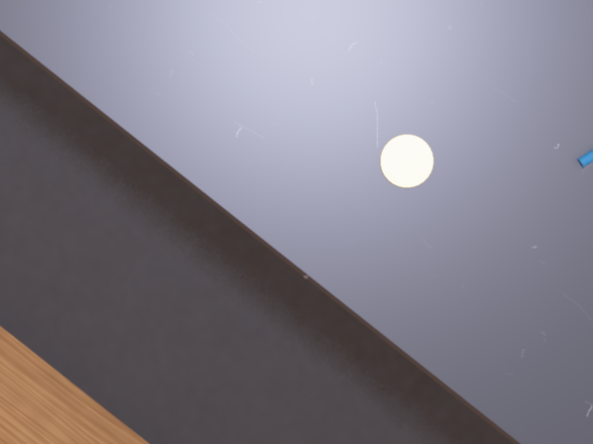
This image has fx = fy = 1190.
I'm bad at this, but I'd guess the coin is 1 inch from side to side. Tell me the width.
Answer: about 0.9 inches
